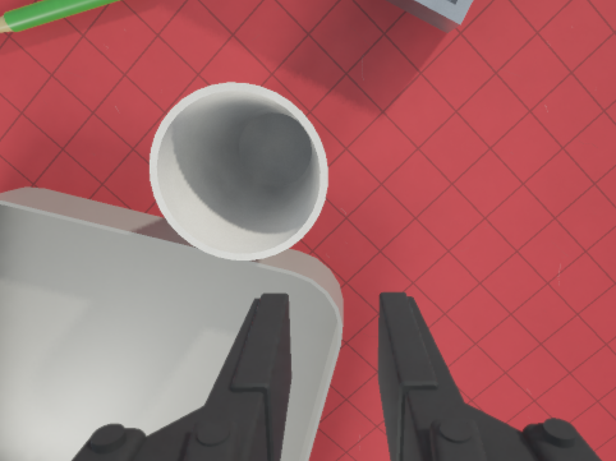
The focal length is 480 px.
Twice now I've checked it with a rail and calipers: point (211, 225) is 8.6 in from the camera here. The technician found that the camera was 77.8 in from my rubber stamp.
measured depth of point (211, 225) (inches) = 8.6
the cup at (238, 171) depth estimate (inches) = 11.1
